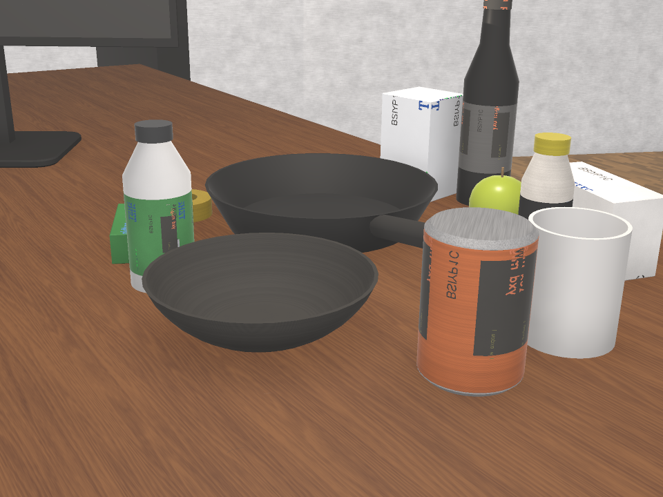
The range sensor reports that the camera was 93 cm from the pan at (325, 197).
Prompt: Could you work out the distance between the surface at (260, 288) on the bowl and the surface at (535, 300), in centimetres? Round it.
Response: Around 22 cm

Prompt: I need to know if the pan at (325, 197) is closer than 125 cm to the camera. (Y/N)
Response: Y

